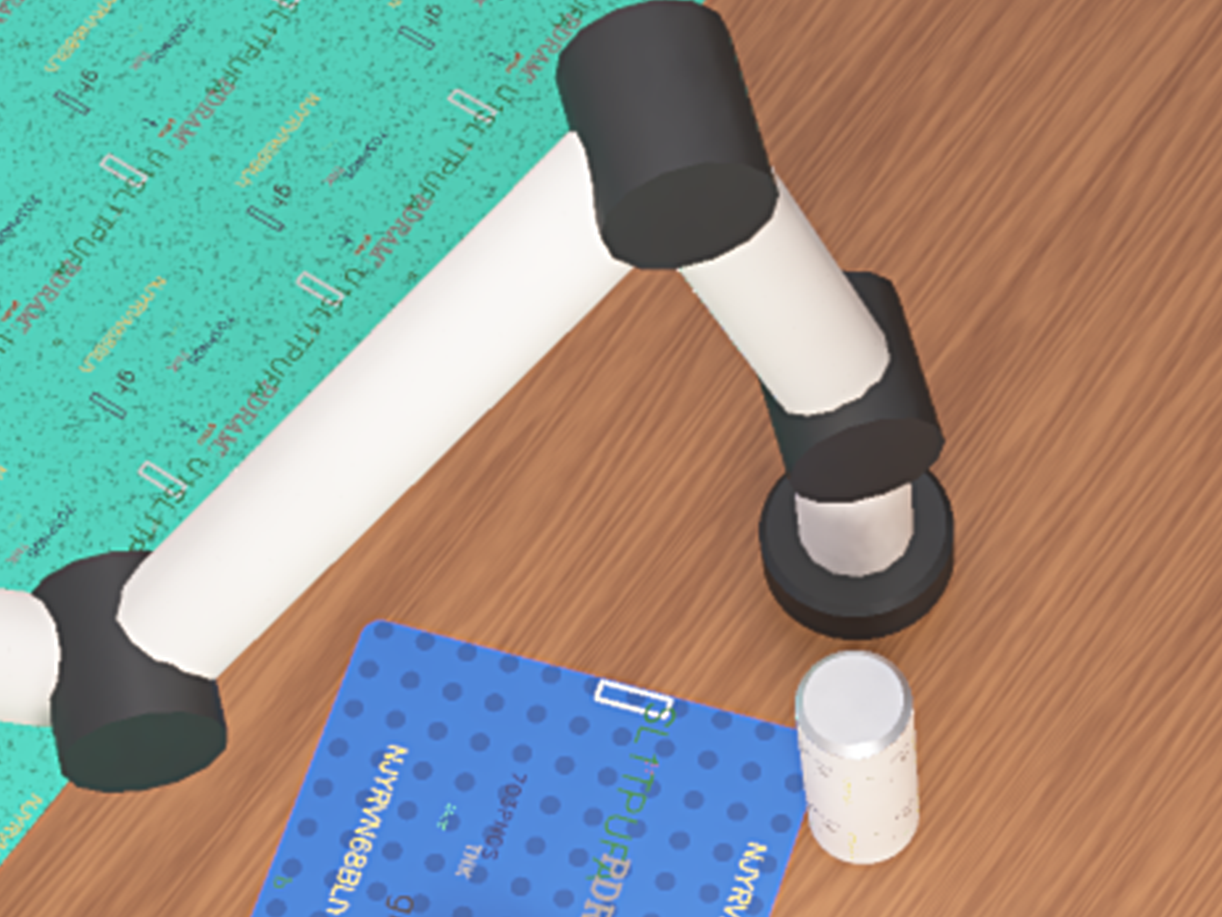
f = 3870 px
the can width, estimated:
0.05 m
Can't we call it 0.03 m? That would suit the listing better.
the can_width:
0.05 m
